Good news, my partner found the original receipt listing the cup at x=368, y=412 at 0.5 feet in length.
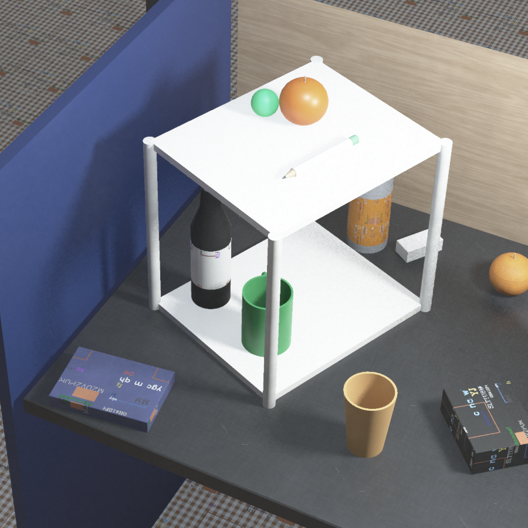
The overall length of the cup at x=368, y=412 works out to 0.5 feet.
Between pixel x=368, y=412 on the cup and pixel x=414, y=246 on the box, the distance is 1.9 feet.
